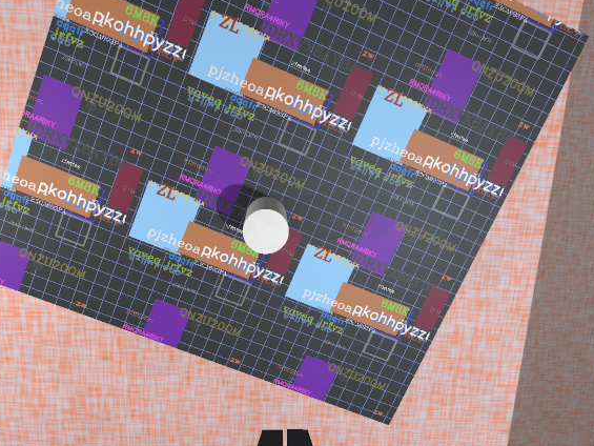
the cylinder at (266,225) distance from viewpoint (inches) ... 14.9
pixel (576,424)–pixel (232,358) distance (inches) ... 50.2
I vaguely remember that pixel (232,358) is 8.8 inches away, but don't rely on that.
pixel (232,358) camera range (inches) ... 18.3
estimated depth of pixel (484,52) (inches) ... 16.3
